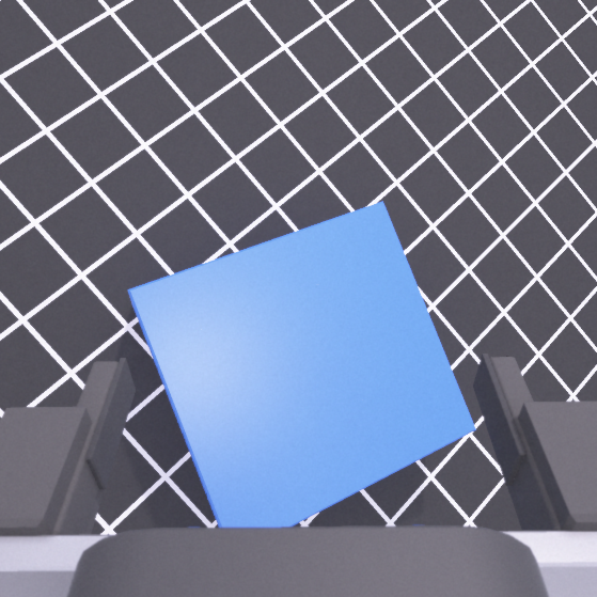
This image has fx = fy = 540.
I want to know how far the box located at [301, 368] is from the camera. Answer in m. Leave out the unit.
0.222
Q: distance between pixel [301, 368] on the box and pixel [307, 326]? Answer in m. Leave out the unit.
0.018
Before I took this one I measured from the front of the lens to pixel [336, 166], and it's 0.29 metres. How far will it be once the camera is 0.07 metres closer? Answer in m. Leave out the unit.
0.22
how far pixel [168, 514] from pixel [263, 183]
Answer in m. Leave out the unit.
0.166
